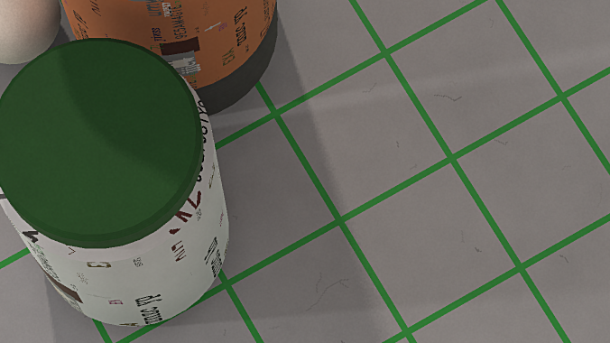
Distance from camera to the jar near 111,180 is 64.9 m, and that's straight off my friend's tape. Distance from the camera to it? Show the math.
64.9 m can't be right, so I'll go by the picture.
Physical size ≈ 7.9 cm
Edge pixels: (0, 203), (217, 162)
Size in pixels = √((217 − 0)² + (203 − 162)²) = 221 px
Focal length ≈ 1820 px
Distance = focal length × physical size / size in pixels = 1820 × 7.9 / 221 = 65.1 cm
